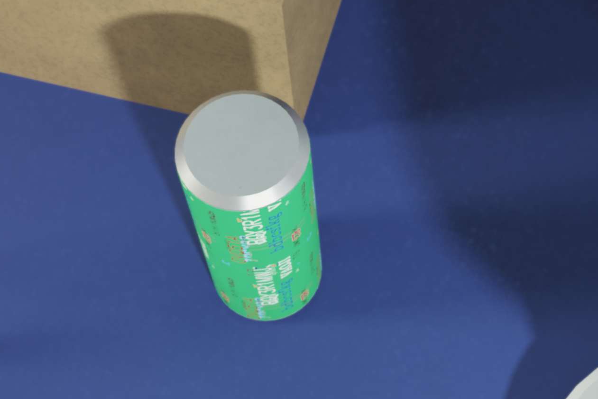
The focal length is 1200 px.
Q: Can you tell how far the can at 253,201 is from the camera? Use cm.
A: I'd estimate 45.8 centimetres.
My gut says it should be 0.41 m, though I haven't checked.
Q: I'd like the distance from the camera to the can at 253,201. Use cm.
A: Somewhere near 45.8 centimetres.
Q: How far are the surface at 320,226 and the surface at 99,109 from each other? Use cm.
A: I'd say 13.5 centimetres.
